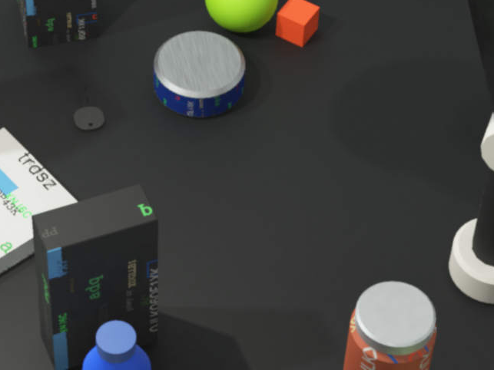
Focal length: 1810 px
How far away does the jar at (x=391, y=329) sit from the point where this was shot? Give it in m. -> 1.4 metres
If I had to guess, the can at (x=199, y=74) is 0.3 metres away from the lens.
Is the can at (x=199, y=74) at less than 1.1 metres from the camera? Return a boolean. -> False
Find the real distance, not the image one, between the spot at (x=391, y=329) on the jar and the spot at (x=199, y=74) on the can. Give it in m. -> 0.4 metres
